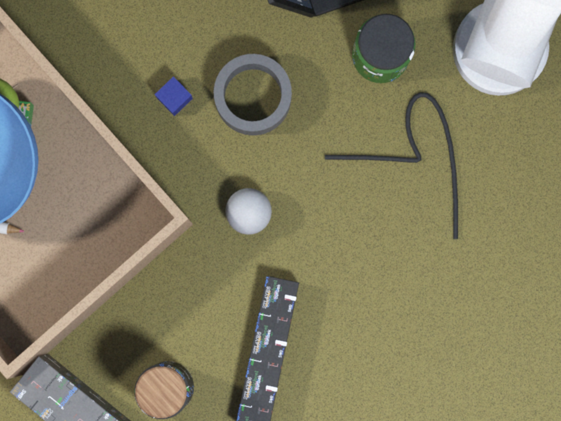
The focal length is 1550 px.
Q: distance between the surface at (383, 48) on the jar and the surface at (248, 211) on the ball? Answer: About 0.9ft
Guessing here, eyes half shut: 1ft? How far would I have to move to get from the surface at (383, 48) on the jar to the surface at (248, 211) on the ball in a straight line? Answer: About 0.9ft
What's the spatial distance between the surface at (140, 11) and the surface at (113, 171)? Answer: About 0.7ft
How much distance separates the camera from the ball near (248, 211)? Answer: About 6.5ft
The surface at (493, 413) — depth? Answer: About 6.7ft
